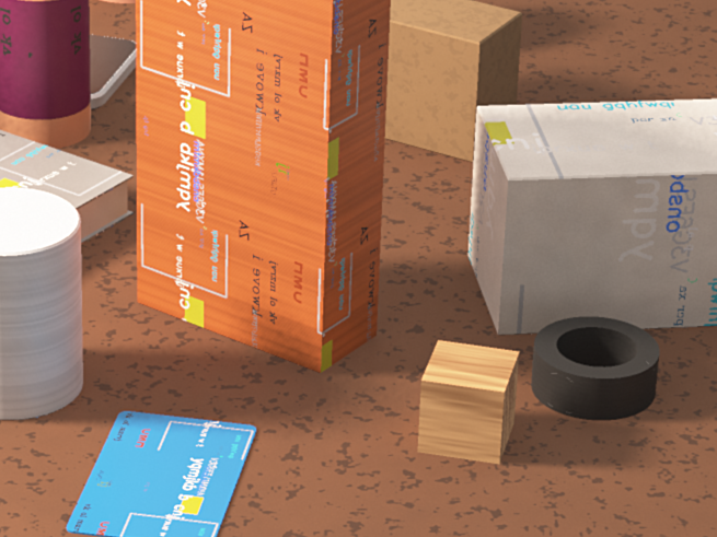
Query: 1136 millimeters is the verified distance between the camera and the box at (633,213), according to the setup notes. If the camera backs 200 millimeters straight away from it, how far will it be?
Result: 1336 millimeters
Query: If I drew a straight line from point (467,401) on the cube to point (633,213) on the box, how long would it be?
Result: 127 millimeters
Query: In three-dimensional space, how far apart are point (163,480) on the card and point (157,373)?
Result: 80 millimeters
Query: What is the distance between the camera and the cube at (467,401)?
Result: 1057 millimeters
